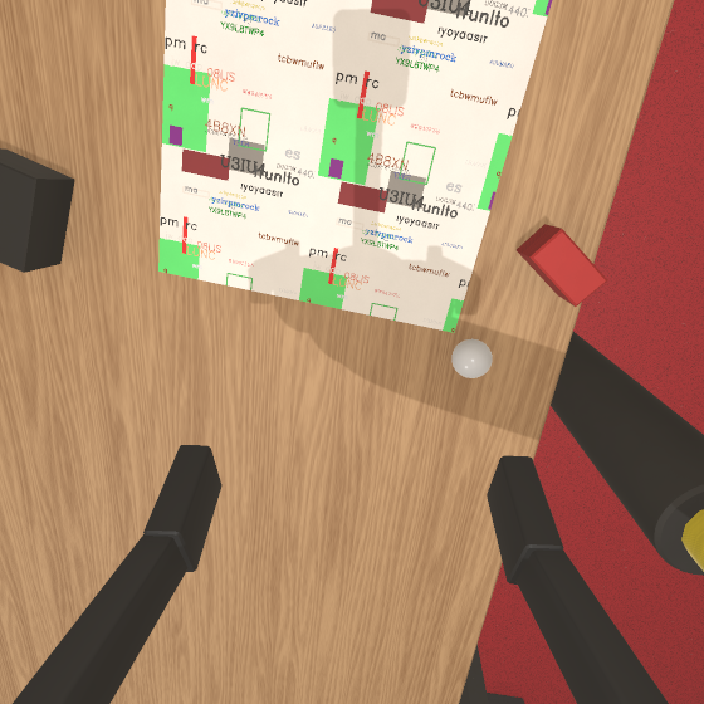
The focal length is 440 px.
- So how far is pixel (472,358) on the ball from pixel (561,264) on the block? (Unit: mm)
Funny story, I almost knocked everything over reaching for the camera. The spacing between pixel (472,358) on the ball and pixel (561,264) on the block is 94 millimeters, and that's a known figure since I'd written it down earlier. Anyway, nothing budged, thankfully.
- 94 millimeters.
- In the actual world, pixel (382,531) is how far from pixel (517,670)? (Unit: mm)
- About 1799 millimeters.
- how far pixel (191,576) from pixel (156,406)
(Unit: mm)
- About 220 millimeters.
